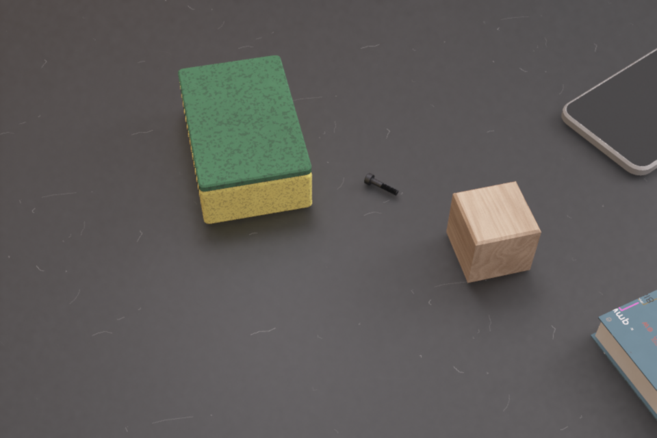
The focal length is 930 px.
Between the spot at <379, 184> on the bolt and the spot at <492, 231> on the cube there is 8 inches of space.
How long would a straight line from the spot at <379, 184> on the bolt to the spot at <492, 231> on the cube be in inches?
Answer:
8 inches.
